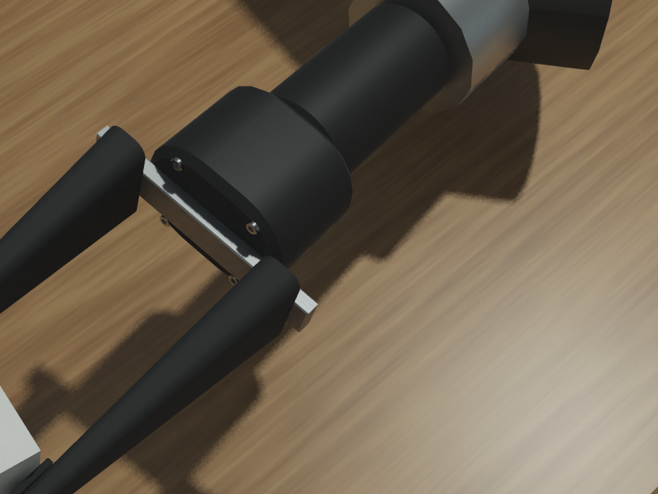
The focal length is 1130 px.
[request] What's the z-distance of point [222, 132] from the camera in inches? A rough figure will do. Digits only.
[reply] 15
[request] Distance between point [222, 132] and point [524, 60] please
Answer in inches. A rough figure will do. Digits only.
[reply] 6
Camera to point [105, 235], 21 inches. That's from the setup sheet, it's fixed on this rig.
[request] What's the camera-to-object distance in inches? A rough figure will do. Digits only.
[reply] 21
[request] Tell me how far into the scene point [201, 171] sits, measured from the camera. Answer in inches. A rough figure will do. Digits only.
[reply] 15
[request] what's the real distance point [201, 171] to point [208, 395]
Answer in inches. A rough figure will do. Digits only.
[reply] 6
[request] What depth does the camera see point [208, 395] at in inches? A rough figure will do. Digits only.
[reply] 20
